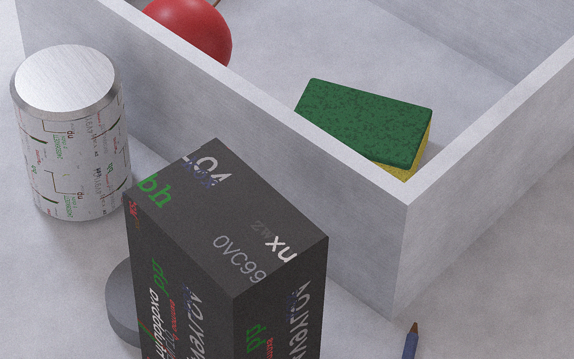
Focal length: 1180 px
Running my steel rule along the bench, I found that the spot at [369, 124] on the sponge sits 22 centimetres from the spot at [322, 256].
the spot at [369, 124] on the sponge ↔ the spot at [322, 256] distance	22 centimetres
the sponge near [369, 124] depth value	72.2 centimetres
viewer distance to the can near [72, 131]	64.4 centimetres
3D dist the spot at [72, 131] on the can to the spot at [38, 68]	4.5 centimetres
